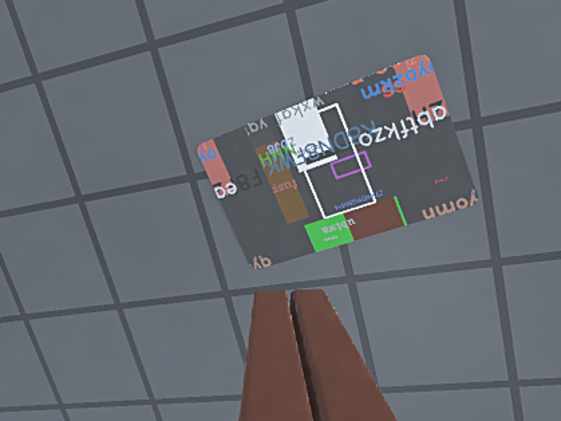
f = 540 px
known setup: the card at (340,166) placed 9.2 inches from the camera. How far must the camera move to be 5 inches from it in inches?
4.2 inches
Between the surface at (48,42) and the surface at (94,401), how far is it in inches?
~8 inches
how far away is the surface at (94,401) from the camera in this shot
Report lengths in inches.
~12.3 inches
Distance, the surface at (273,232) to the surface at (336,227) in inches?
~1.1 inches
